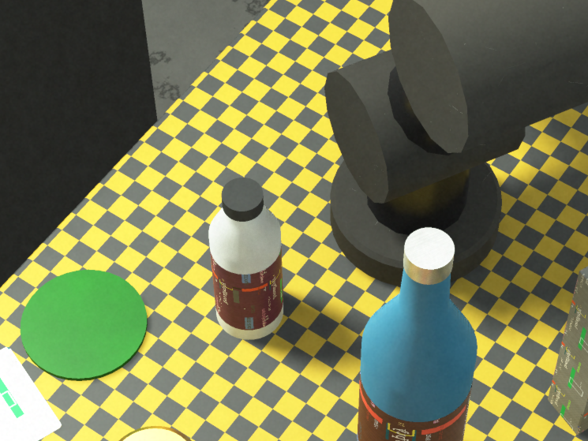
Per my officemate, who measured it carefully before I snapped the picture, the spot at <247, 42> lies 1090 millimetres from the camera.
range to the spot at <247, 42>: 1090 millimetres
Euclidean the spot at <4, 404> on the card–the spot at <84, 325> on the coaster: 67 millimetres
